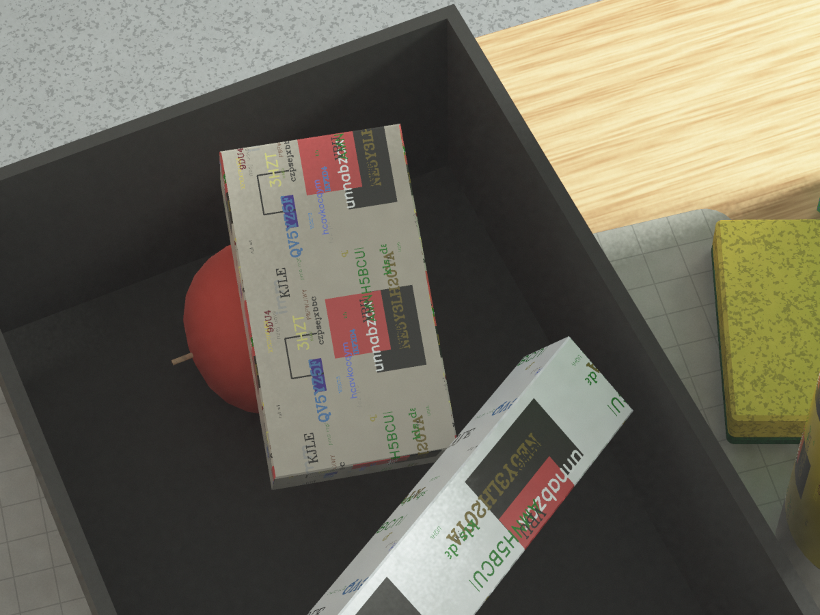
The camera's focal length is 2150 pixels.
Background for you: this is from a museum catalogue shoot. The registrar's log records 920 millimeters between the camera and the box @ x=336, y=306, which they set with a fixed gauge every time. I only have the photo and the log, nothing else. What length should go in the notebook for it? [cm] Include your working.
Depth ≈ 92.0 cm, as given
Edge pixels: (309, 138), (365, 473)
Apparent span = sqrt((365 - 309)^2 + (473 - 138)^2) = 340 px
Physical span = depth * apparent span / focal length = 92.0 * 340 / 2150 = 14.5 cm
